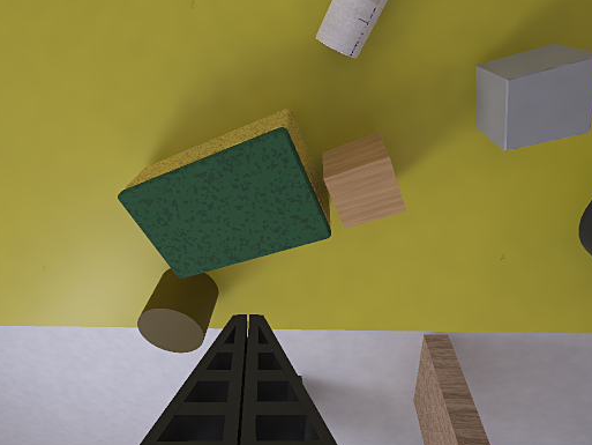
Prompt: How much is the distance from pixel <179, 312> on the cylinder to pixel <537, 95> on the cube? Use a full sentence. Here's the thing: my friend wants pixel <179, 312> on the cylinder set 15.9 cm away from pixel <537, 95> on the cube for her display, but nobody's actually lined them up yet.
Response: Between pixel <179, 312> on the cylinder and pixel <537, 95> on the cube, the distance is 21.9 cm.

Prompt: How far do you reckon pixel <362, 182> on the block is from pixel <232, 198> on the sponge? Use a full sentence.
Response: The 3D distance between pixel <362, 182> on the block and pixel <232, 198> on the sponge comes to 6.5 cm.

